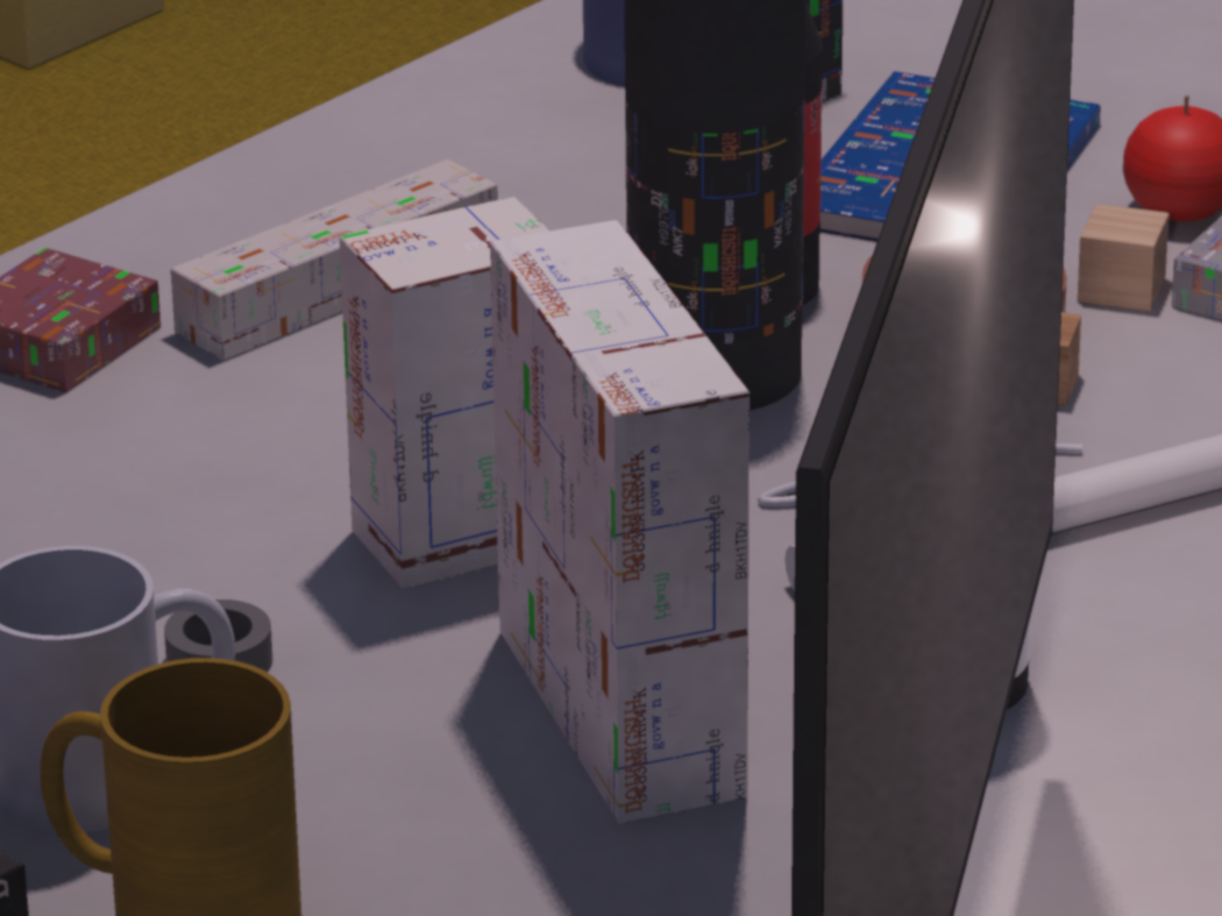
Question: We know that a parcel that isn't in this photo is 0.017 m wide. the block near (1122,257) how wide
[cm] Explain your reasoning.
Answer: Distance from the camera ≈ 246.9 cm
Edge pixels: (1079, 252), (1165, 262)
Span in the image = √((1165 - 1079)² + (262 - 252)²) = 87 px
Focal length ≈ 4810 px
Physical span = distance from the camera × span in the image / focal length = 246.9 × 87 / 4810 = 4.5 cm
